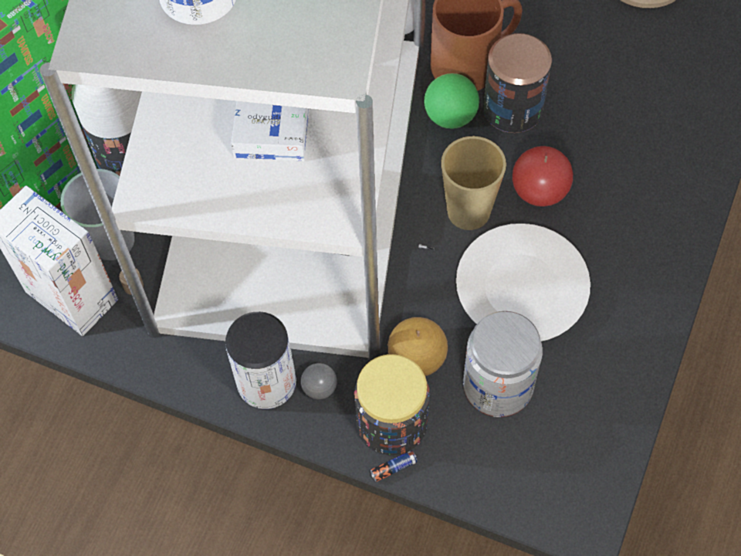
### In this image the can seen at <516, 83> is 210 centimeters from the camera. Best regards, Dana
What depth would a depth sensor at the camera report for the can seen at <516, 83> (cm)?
The answer is 210 cm.

